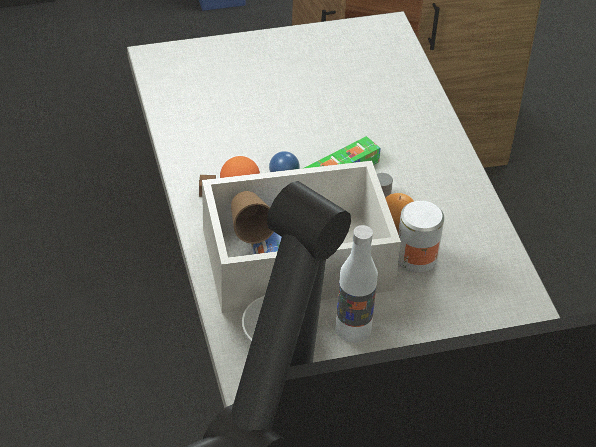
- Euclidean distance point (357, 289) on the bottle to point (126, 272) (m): 1.51
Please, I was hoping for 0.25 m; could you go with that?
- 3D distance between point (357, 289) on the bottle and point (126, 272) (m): 1.51
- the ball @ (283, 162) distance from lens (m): 2.52
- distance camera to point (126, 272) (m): 3.62
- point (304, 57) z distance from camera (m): 2.82
